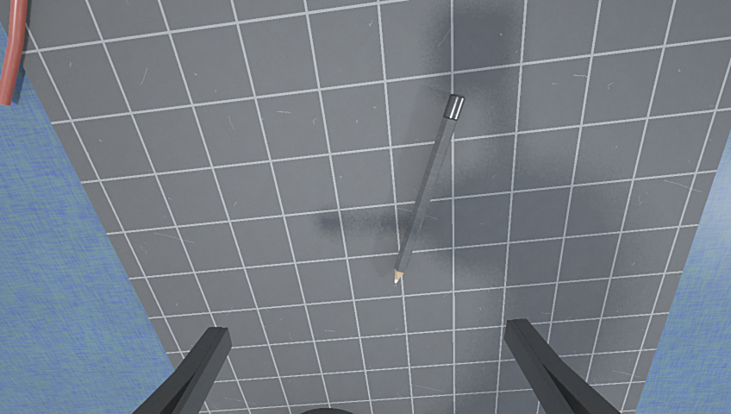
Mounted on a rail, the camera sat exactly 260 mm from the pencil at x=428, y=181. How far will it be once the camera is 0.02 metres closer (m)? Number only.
0.24
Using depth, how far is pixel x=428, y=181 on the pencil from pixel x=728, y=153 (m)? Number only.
0.26
